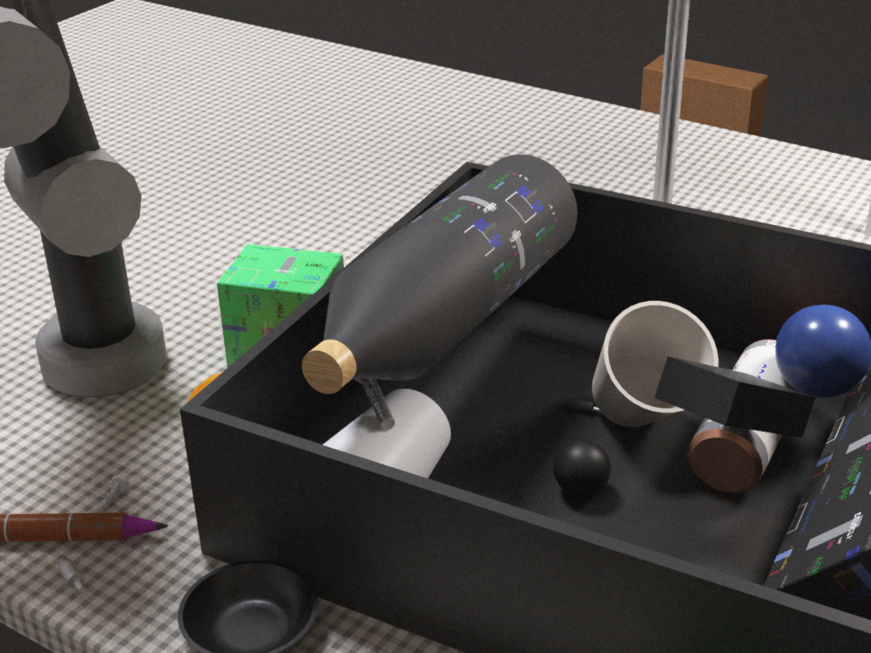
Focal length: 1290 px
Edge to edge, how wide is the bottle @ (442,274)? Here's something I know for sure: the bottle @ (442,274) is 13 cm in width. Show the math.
Physical size = 13.0 cm, as given
Answer: 13.0 cm
